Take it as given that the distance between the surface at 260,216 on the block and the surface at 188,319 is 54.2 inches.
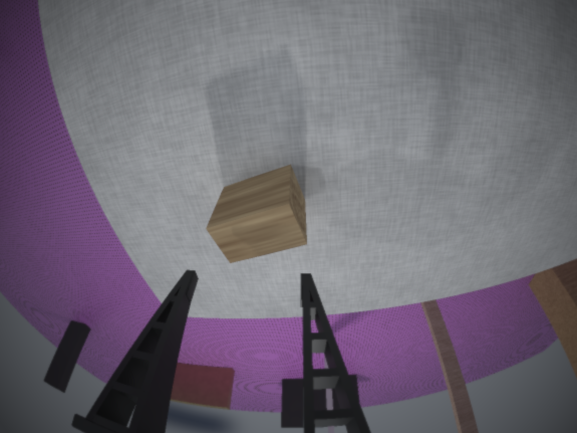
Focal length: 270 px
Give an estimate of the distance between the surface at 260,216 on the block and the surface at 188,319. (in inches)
54.2
